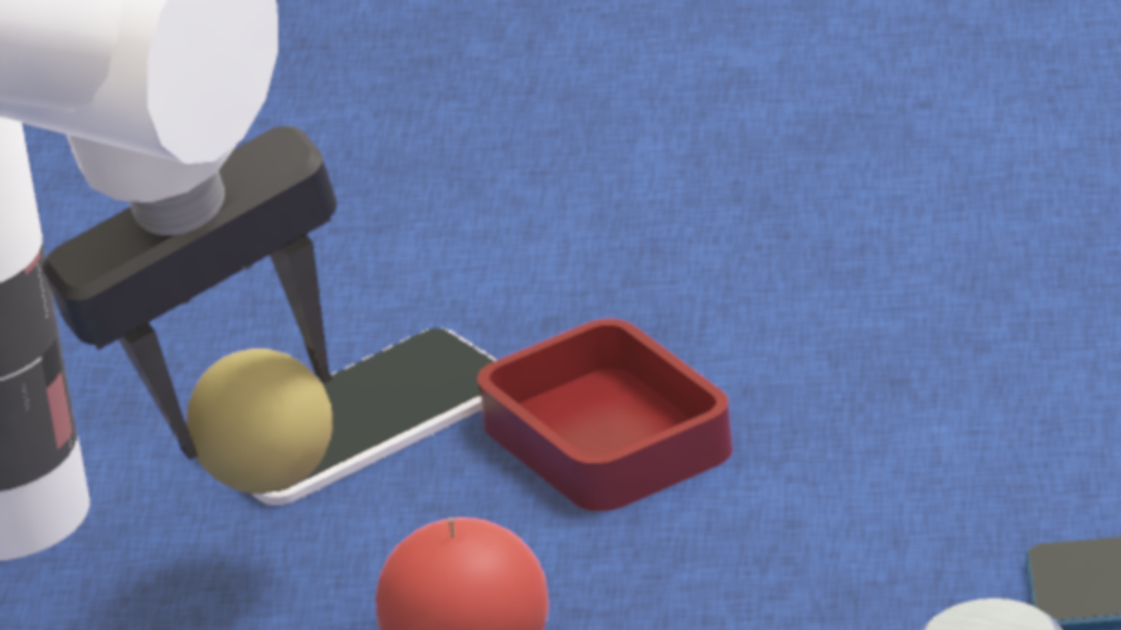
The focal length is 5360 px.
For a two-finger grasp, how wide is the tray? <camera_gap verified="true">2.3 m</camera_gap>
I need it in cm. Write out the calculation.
Distance ≈ 230.0 cm (from the question)
Endpoints: (512, 453), (701, 375)
Apparent size = √((701 − 512)² + (453 − 375)²) = 204 px
Actual size = distance × apparent size ÷ focal length = 230.0 × 204 ÷ 5360 = 8.8 cm
